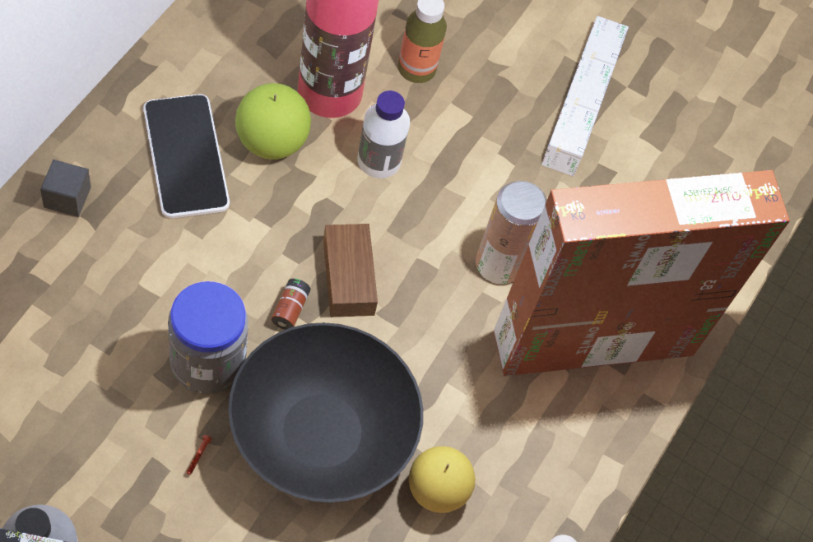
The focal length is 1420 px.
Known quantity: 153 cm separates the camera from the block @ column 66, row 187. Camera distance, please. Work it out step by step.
Depth: about 153.0 cm, as given
There's nothing to calculate: the depth is 153.0 cm.
